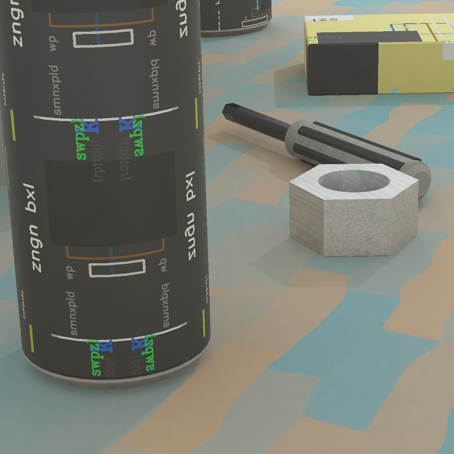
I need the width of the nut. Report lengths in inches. 1.7 inches.
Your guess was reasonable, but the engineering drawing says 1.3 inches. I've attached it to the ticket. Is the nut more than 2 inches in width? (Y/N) N.
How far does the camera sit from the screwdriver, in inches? 14.8 inches.
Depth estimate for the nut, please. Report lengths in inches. 12.4 inches.
